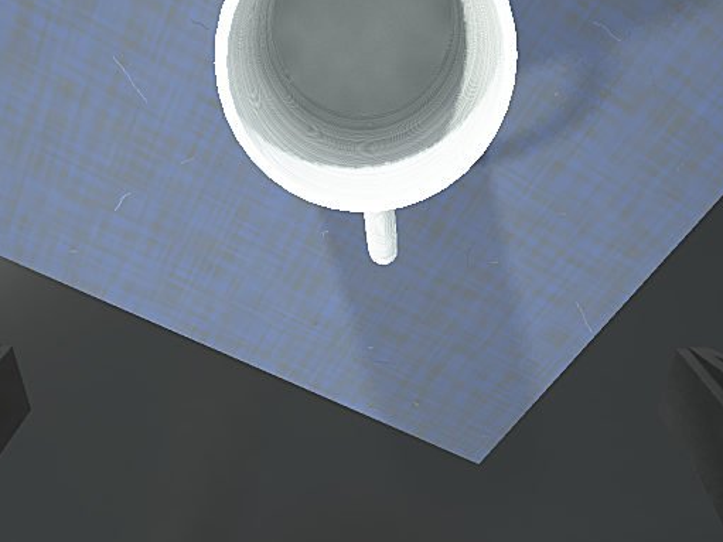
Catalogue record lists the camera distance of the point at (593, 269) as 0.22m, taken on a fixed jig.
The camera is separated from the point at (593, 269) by 0.22m.
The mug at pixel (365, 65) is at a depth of 0.18m.
